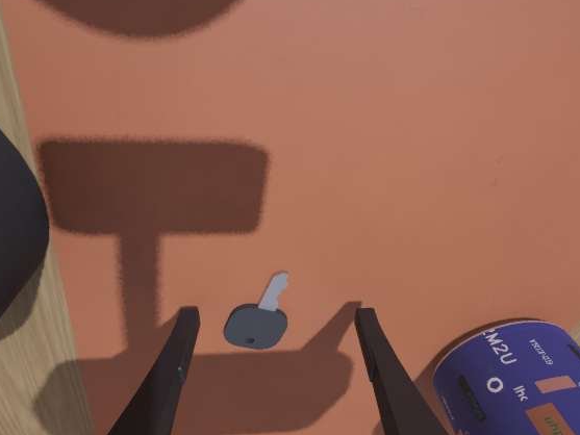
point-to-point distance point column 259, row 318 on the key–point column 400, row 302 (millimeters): 65
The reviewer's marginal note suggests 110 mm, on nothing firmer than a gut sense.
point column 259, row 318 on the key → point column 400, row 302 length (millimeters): 65
